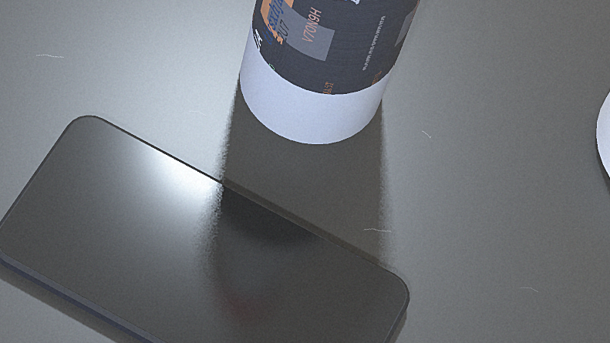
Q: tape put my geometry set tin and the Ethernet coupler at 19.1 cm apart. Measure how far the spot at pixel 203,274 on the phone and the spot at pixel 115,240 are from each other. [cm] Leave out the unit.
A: 3.6
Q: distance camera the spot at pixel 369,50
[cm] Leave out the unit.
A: 62.8
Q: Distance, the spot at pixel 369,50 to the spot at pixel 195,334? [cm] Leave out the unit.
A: 12.5
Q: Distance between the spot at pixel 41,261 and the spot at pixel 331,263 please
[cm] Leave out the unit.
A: 11.2
